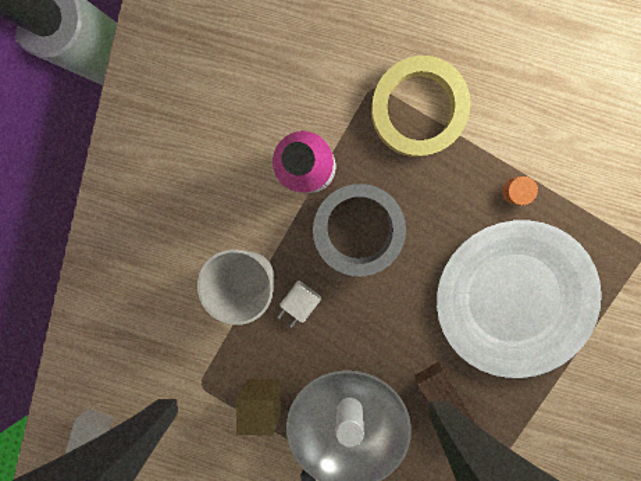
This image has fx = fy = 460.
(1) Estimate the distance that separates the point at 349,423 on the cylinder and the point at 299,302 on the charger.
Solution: 0.15 metres
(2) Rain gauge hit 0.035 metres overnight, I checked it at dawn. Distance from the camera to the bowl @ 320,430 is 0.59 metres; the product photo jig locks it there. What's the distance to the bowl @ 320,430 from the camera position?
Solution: 0.59 metres
